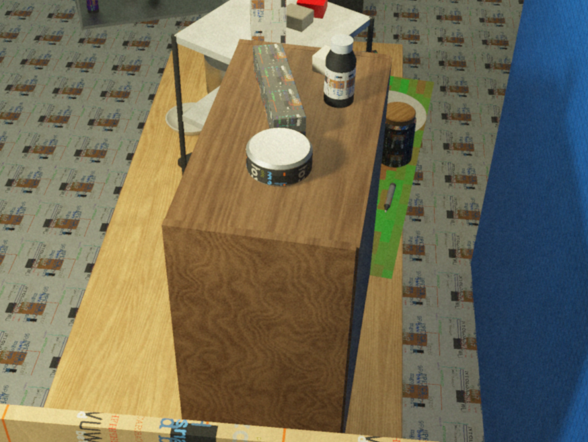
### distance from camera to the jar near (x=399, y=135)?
187 cm.

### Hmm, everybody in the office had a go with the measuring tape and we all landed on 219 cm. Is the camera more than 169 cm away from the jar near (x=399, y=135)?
Yes.

